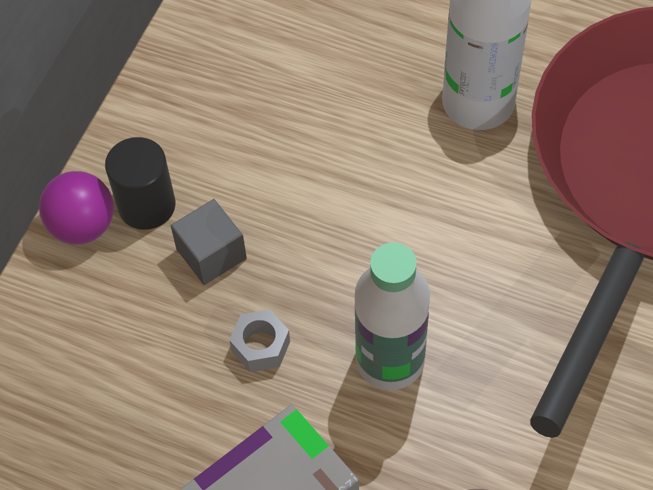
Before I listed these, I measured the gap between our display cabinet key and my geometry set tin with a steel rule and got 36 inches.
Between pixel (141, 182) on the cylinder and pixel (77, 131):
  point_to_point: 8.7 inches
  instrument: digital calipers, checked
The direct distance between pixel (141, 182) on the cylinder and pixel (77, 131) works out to 8.7 inches.
